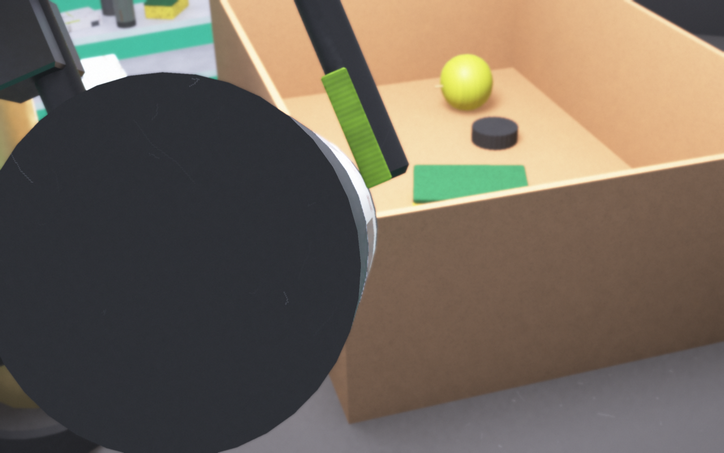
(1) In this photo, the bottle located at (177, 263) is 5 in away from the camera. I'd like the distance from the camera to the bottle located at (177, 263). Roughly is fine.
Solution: 5 in
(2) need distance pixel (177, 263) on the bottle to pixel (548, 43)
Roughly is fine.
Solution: 36 in
